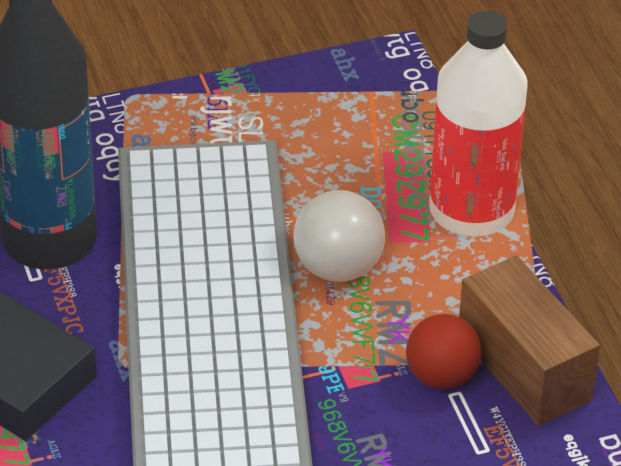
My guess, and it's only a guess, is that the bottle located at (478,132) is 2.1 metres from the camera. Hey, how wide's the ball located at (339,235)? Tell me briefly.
The ball located at (339,235): about 0.07 metres.
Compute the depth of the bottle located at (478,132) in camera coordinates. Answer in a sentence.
Its depth is about 1.99 metres.
